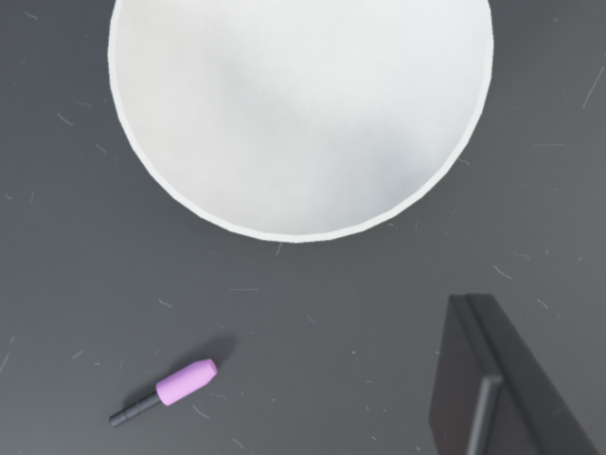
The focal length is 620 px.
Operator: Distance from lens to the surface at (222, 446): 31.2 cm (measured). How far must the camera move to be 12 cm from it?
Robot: 19.2 cm.
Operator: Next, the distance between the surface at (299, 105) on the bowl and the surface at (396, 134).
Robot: Approx. 4.9 cm.
